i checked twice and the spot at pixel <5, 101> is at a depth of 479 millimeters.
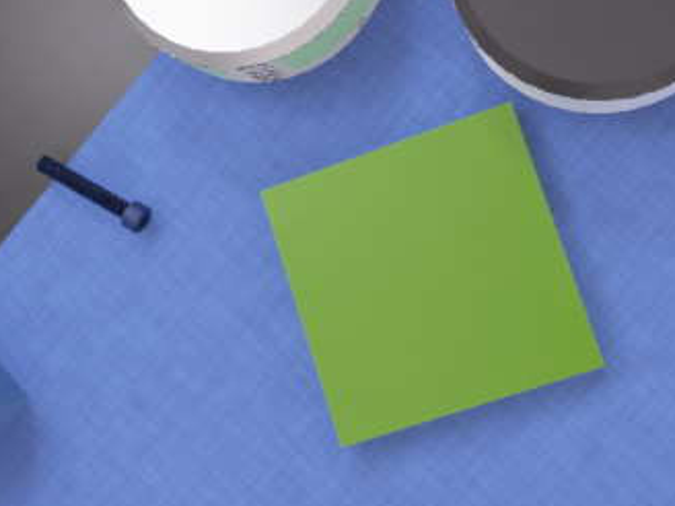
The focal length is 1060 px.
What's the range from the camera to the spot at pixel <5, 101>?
479 millimeters
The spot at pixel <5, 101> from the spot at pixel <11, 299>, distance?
89 millimeters
